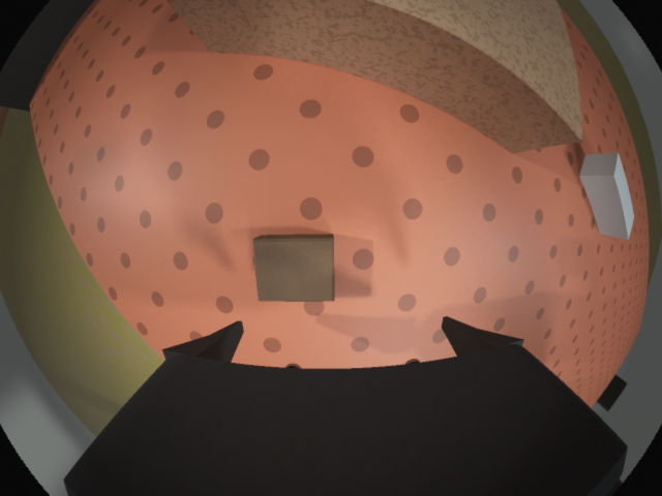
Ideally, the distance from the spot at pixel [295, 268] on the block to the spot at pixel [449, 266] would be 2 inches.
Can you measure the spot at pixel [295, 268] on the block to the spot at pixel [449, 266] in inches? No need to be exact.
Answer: About 4 inches, straight-line.
